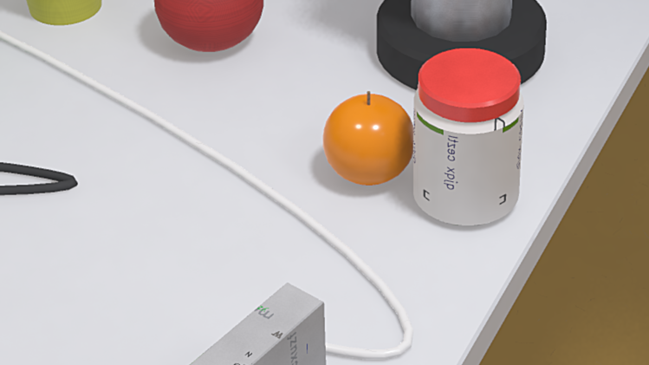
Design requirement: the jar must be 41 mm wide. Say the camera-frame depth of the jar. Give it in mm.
approx. 976 mm

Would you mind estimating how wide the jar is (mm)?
approx. 70 mm

